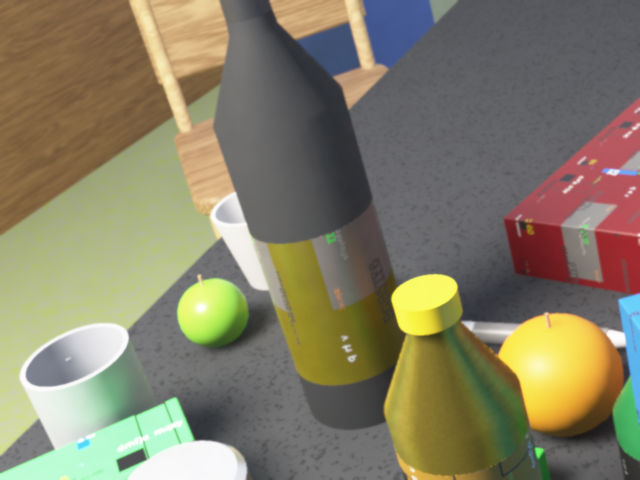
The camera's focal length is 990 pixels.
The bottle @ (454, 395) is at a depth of 450 millimetres.
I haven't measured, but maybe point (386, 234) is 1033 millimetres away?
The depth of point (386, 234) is 963 millimetres.
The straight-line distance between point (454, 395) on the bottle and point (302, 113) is 226 millimetres.
